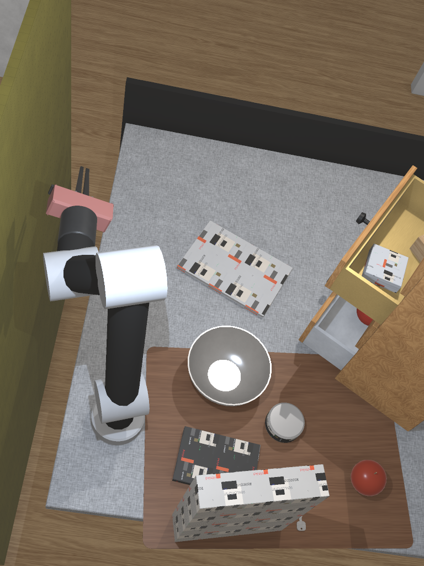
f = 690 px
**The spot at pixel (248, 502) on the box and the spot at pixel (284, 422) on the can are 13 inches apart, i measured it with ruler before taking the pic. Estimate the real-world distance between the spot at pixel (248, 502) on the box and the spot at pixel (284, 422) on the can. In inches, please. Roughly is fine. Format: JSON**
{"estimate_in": 13}

